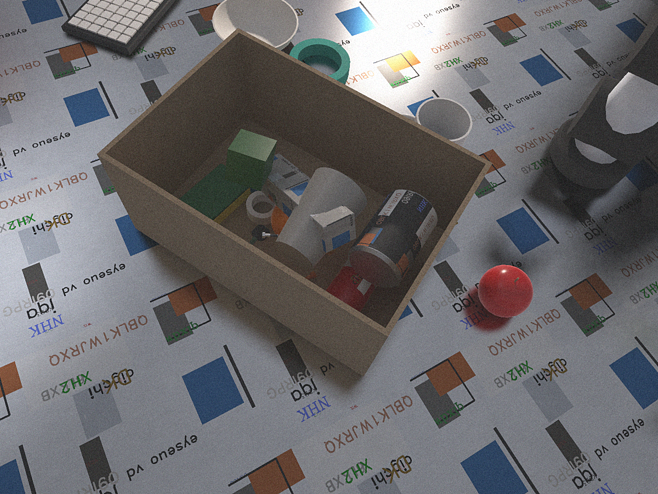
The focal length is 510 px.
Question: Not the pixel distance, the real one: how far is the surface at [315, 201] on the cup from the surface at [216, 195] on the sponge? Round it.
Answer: 19 cm

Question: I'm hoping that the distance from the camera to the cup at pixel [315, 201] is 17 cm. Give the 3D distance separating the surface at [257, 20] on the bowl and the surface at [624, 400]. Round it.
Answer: 85 cm

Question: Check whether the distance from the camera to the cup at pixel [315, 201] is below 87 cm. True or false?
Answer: True

